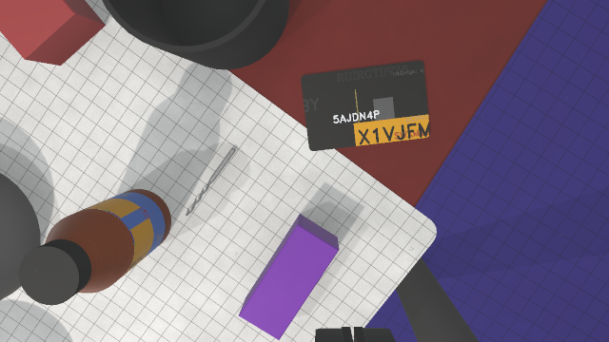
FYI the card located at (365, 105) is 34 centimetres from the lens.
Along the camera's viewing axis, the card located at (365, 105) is 34 centimetres out.
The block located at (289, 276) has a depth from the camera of 32 centimetres.
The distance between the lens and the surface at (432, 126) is 34 centimetres.
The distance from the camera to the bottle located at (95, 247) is 26 centimetres.
